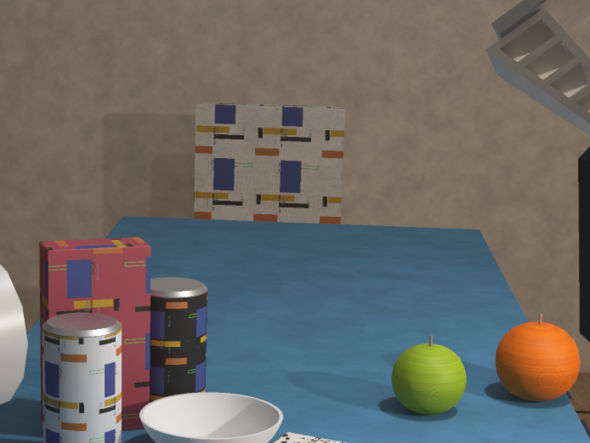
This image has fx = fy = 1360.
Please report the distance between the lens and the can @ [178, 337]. 1.26 m
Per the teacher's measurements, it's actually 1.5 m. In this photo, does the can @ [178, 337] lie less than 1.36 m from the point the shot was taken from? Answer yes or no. No
